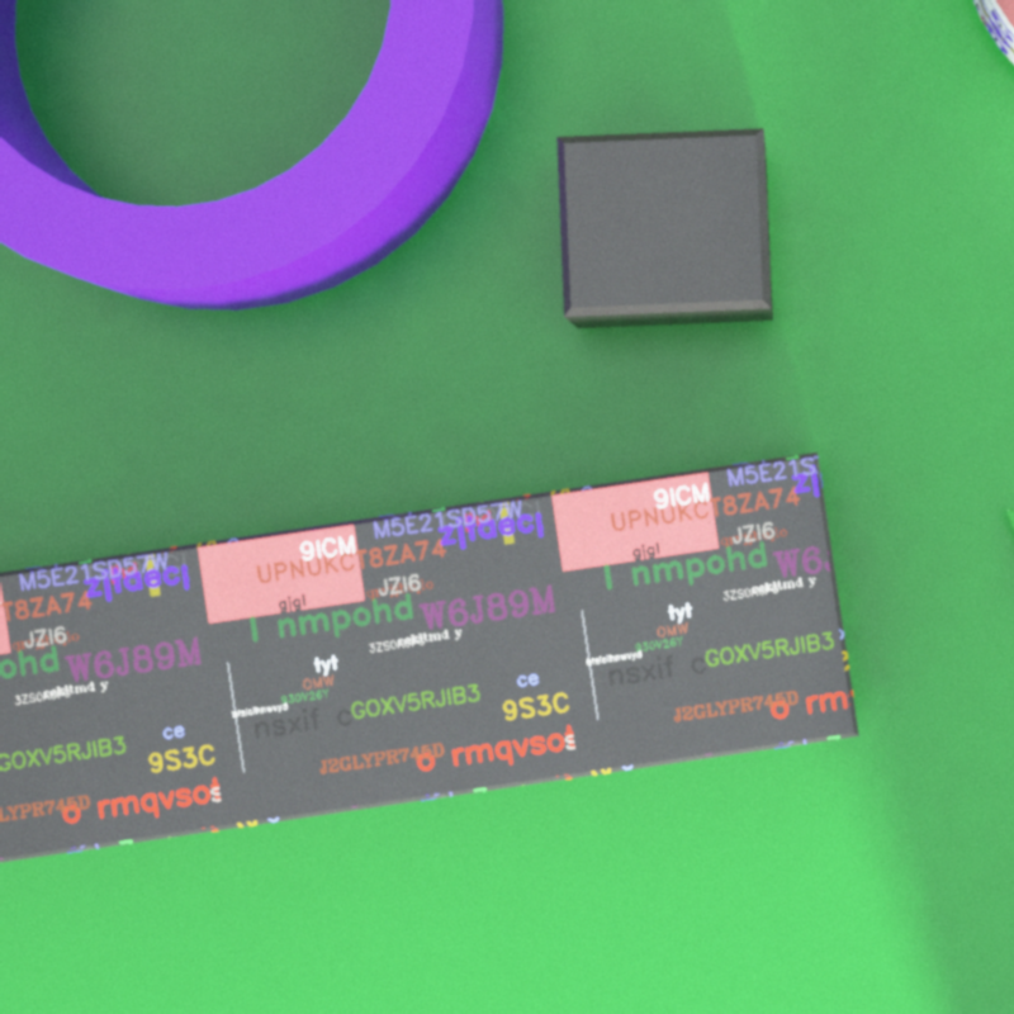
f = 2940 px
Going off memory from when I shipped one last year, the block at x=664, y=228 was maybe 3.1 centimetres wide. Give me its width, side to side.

3.6 centimetres

